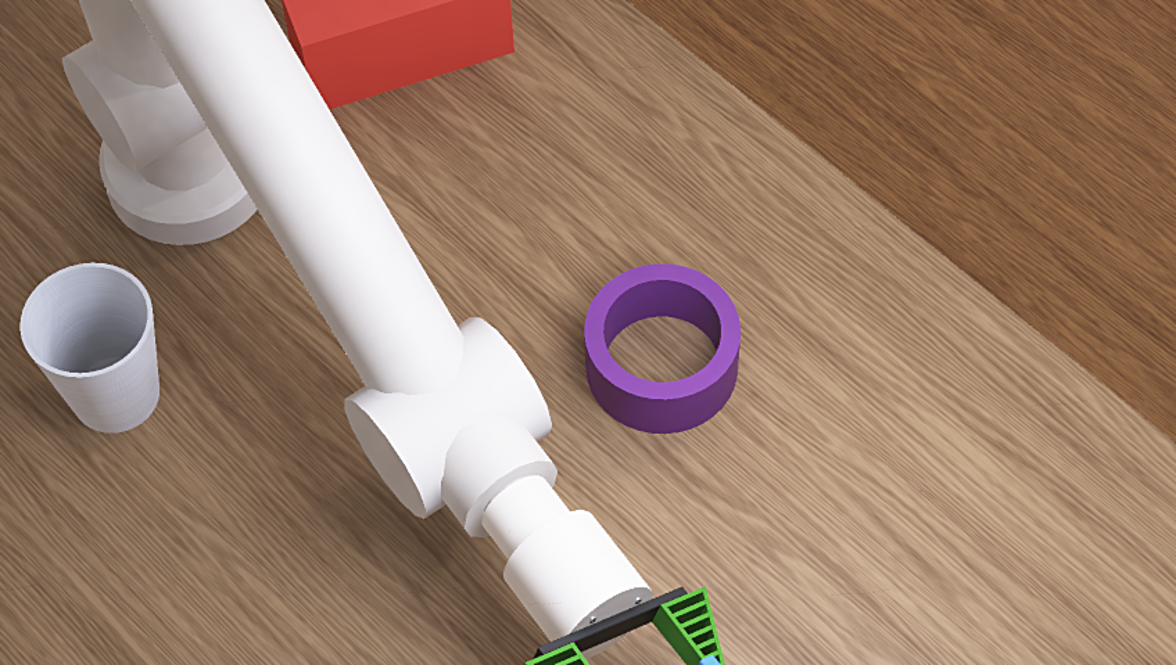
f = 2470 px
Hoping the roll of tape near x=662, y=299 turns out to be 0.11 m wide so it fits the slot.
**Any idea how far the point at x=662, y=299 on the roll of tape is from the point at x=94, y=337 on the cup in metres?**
0.37 m

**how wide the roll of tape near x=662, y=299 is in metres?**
0.1 m

